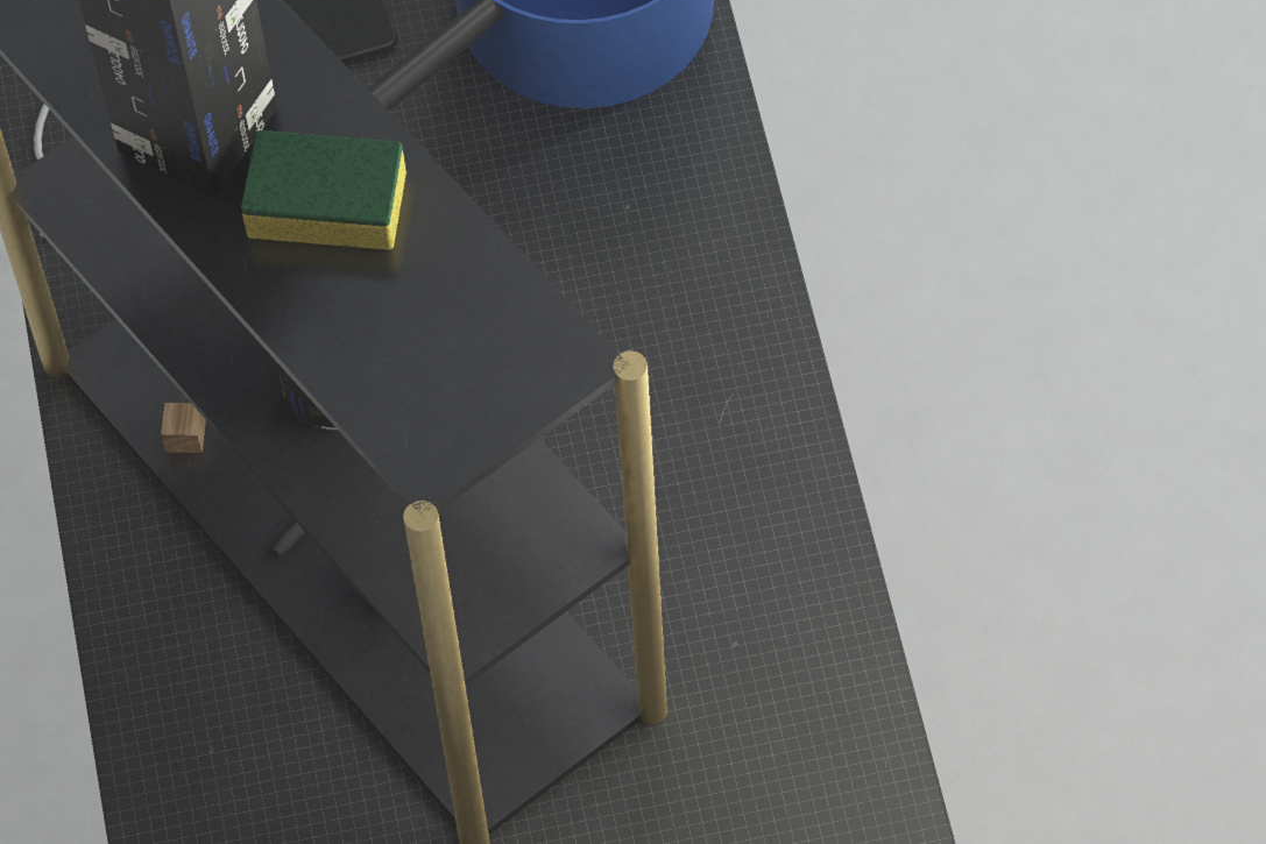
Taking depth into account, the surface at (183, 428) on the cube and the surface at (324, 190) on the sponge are 0.5m apart.
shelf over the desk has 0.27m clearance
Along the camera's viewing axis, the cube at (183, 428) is 2.9m out.
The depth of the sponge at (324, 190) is 2.4m.
